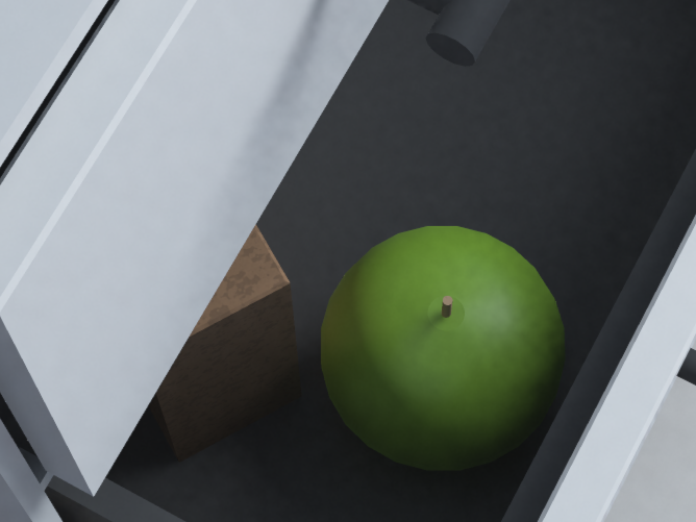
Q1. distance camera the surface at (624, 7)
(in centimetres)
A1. Approximately 63.7 cm

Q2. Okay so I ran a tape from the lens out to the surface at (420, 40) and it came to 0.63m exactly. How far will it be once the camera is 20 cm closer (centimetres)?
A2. 43 cm

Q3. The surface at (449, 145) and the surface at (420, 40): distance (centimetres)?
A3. Approximately 3.5 cm

